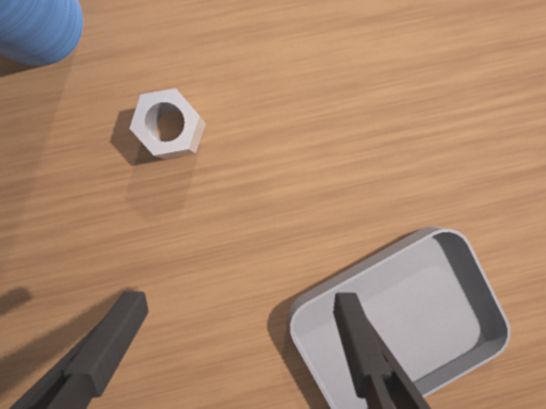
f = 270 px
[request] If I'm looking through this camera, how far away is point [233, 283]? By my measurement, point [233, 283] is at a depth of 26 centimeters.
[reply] 26 centimeters
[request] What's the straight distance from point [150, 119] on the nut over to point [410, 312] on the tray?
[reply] 30 centimeters
